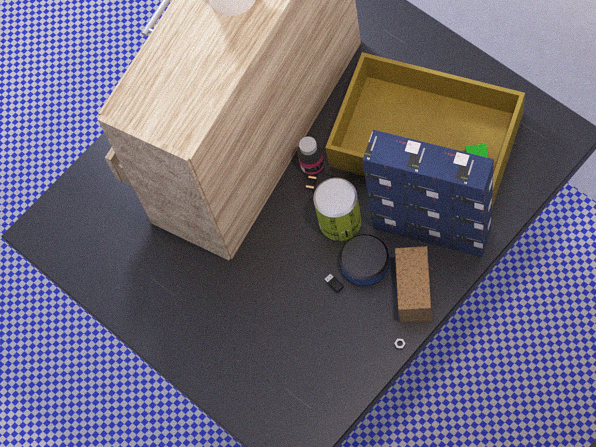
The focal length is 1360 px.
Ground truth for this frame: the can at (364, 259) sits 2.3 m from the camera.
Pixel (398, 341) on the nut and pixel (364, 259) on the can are 0.15 m apart.
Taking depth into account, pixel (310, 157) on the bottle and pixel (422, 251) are 0.26 m apart.
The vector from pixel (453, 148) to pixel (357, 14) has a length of 0.33 m.
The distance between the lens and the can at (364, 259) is 2.3 m.
